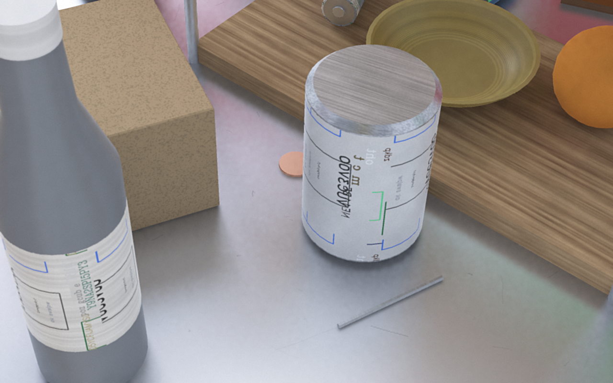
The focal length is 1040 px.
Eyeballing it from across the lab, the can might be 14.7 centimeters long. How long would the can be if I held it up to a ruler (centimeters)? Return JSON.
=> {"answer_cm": 12.6}
